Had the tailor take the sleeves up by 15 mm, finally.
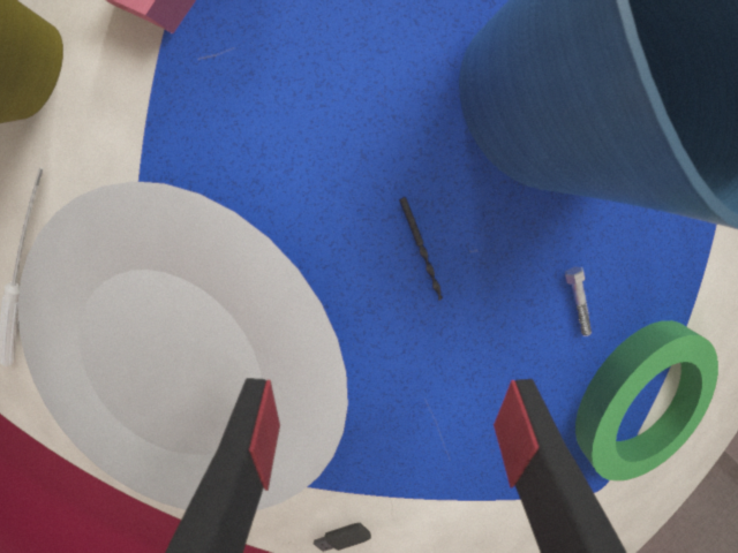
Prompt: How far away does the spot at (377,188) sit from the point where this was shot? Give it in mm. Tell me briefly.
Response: 166 mm.

